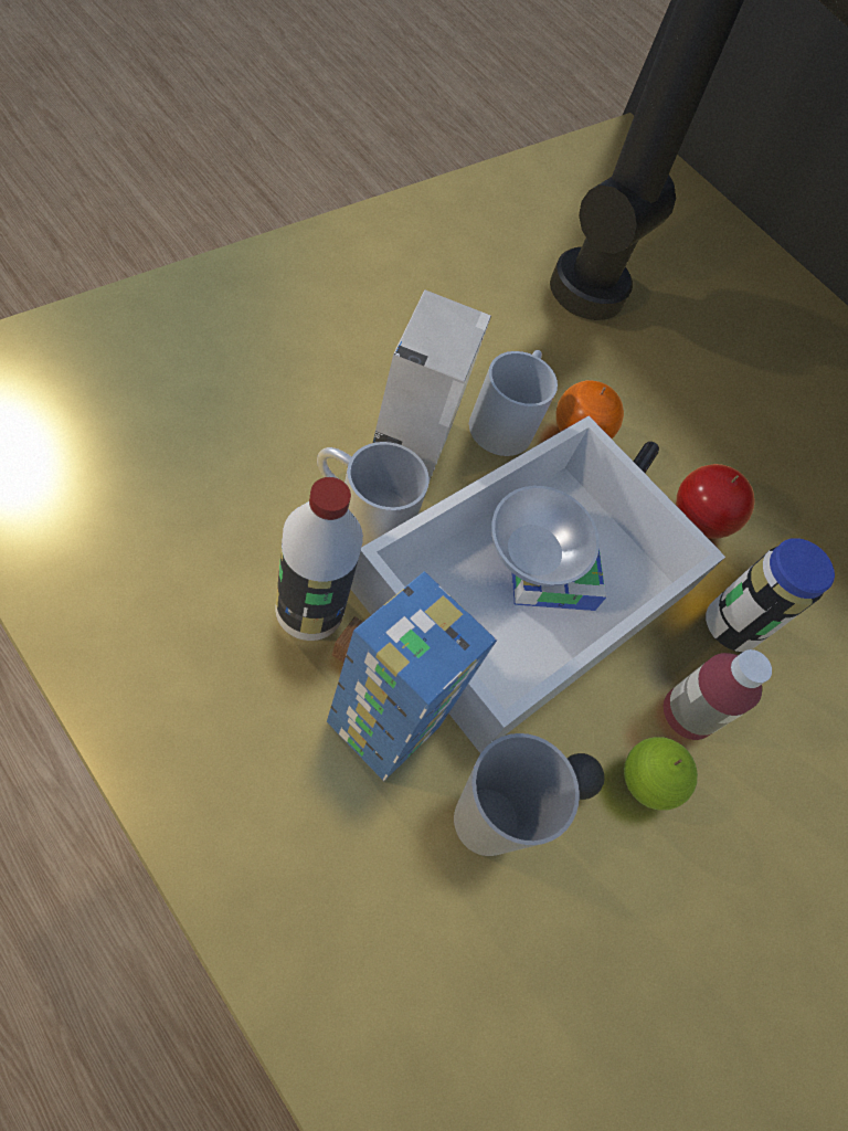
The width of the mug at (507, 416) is 71 mm.
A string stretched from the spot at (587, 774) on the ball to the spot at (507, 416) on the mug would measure 369 mm.
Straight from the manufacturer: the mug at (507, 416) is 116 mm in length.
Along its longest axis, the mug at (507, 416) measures 116 mm.
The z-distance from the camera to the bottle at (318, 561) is 638 mm.
